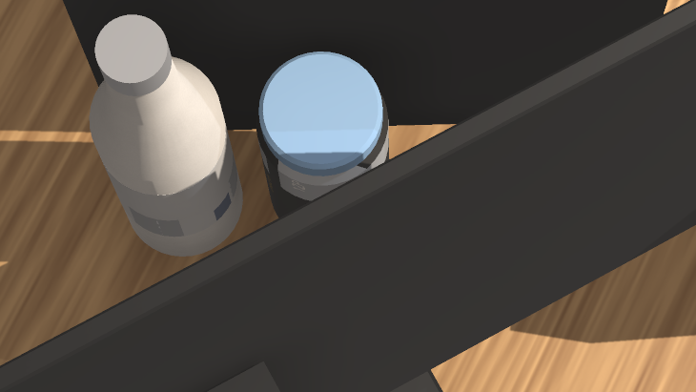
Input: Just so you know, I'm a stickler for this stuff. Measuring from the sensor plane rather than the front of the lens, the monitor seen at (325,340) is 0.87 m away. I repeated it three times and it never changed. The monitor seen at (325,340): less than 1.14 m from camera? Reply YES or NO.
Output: YES.
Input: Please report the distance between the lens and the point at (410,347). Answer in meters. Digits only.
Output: 0.97
